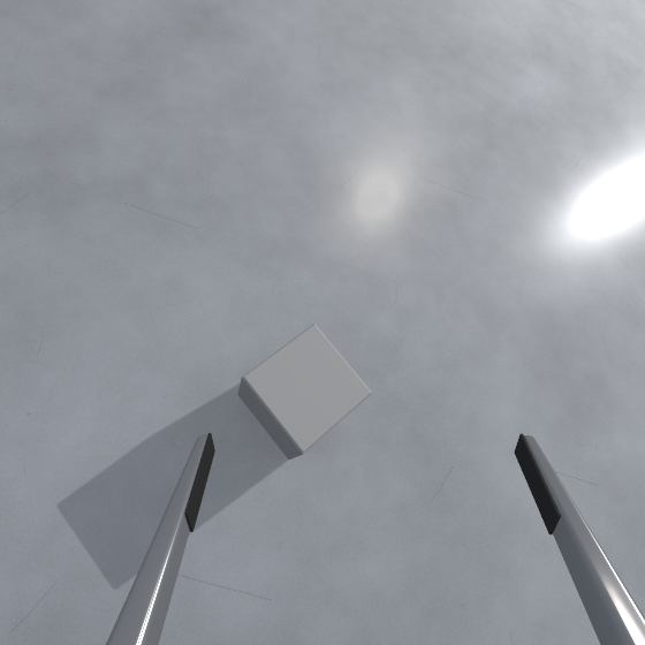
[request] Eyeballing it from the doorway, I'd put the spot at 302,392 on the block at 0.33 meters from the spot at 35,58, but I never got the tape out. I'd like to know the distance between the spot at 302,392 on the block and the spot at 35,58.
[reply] 0.225 meters
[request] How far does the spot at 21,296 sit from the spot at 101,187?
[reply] 0.063 meters
